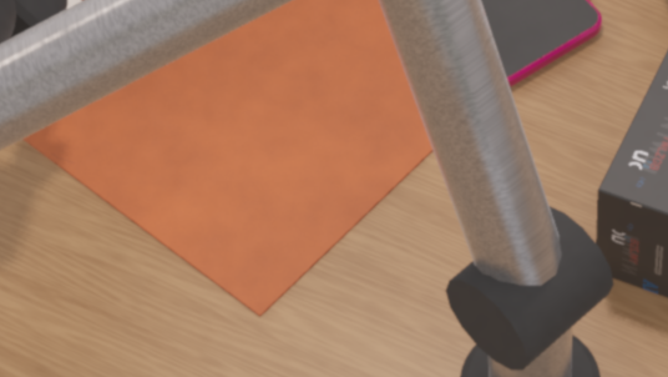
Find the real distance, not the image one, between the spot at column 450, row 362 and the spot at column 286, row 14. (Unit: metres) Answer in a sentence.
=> As the crow flies, the spot at column 450, row 362 to the spot at column 286, row 14 is 0.238 meters.
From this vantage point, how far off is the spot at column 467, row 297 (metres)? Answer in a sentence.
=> The spot at column 467, row 297 is at a depth of 1.204 meters.
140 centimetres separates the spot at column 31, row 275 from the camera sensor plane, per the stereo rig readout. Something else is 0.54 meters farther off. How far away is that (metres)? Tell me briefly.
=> That would be 1.94 meters.
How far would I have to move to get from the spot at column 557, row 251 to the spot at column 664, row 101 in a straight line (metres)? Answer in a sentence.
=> From the spot at column 557, row 251 to the spot at column 664, row 101 it is 0.165 meters.
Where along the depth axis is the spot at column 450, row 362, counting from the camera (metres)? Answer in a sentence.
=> The distance between the lens and the spot at column 450, row 362 is 1.354 meters.
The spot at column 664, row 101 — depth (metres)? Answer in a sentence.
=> The spot at column 664, row 101 sits 1.343 meters from the camera.
